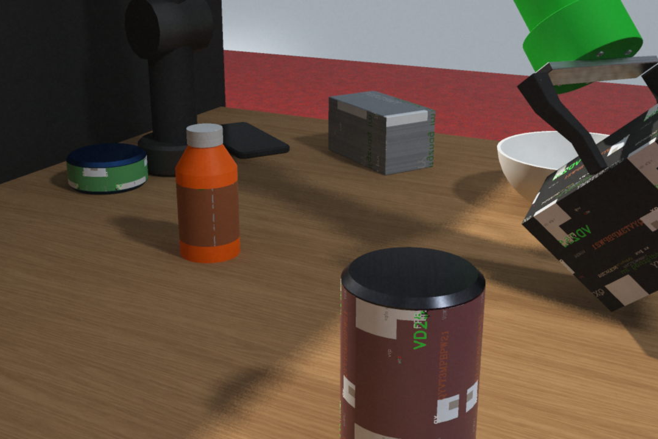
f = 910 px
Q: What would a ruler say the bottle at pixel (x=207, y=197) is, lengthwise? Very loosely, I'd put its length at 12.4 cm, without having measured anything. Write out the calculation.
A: Distance from the camera ≈ 75.8 cm
Edge pixels: (204, 124), (210, 263)
Size in pixels = √((210 − 204)² + (263 − 124)²) = 139 px
Physical size = distance from the camera × size in pixels ÷ focal length = 75.8 × 139 ÷ 910 = 11.6 cm
